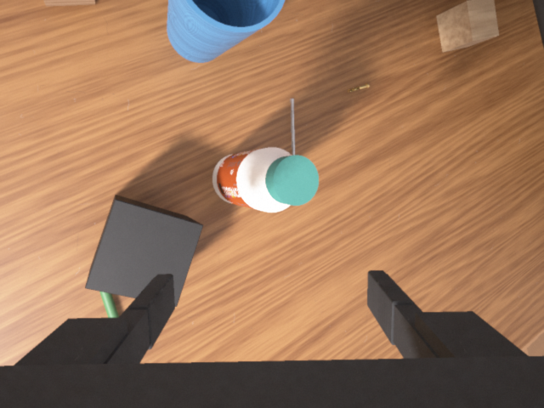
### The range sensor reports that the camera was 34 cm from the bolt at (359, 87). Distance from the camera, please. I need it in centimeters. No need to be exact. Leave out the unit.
34

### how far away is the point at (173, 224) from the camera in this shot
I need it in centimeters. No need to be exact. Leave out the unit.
23

